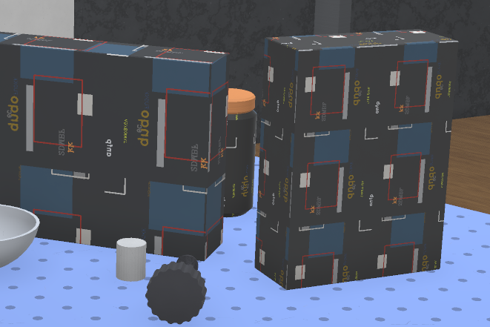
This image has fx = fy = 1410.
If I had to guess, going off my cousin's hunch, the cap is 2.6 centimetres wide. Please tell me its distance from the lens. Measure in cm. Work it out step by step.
True span ≈ 2.5 cm
Edge pixels: (116, 259), (145, 259)
Span in pixels = 145 - 116 = 29 px
Distance = focal length · true span / span in pixels = 1410 · 2.5 / 29 = 121.6 cm
